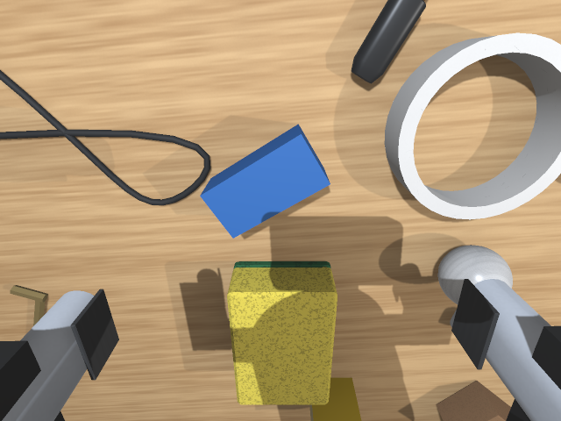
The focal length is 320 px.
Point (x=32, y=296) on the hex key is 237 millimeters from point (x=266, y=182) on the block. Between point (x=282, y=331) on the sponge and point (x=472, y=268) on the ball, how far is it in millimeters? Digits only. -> 144
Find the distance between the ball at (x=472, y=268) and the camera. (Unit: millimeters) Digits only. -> 224
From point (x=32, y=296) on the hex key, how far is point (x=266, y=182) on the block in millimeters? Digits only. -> 237
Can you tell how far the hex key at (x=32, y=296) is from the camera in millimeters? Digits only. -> 275
